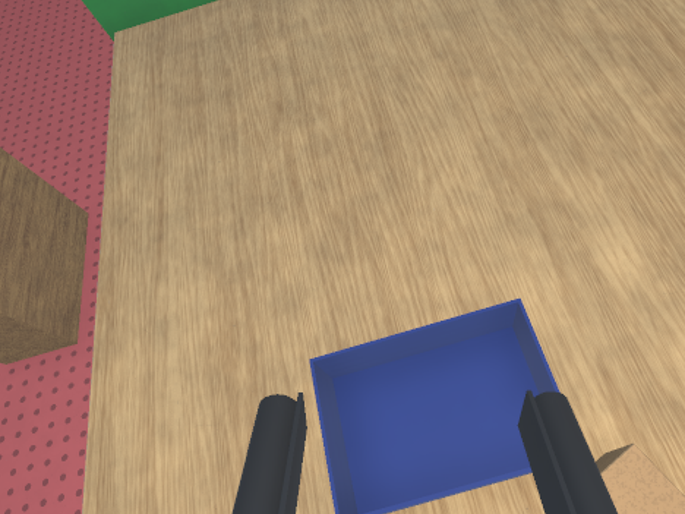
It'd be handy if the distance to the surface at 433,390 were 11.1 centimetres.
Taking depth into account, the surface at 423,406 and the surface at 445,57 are 46.9 centimetres apart.
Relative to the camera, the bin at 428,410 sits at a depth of 43.8 centimetres.
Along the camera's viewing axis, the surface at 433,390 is 44.5 centimetres out.
